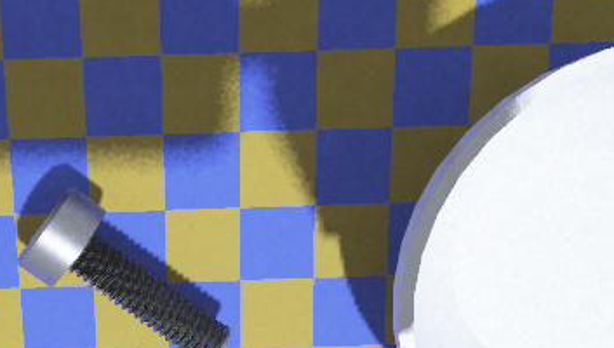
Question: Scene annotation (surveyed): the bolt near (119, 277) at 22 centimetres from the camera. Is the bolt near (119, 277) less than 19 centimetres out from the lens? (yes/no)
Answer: no

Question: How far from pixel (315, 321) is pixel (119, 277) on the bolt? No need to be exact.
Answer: Straight line: 7 centimetres.

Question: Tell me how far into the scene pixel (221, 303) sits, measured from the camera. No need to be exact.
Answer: The depth is 25 centimetres.

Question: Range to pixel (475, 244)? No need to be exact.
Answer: It's 26 centimetres away.

